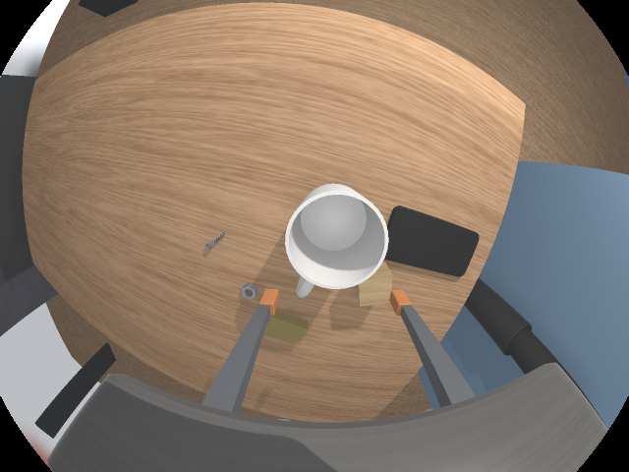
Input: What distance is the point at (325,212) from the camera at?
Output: around 25.1 cm
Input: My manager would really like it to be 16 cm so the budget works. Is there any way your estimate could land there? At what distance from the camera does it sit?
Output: around 25.1 cm
